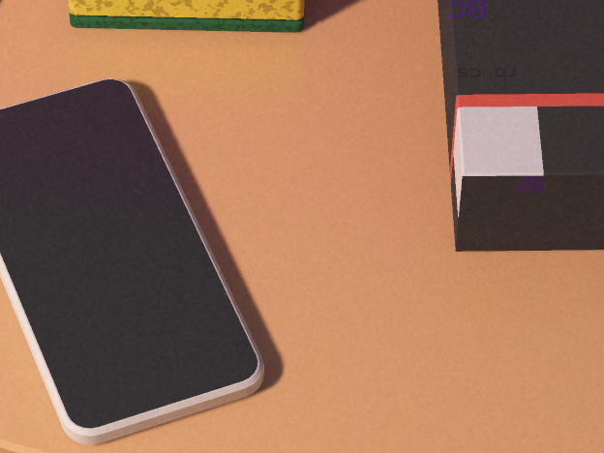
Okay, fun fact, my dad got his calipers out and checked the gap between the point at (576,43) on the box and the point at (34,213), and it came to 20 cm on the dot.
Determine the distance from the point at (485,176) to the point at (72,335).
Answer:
About 15 cm
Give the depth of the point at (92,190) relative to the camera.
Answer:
About 99.1 cm
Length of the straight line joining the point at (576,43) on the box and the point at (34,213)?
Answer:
20 cm
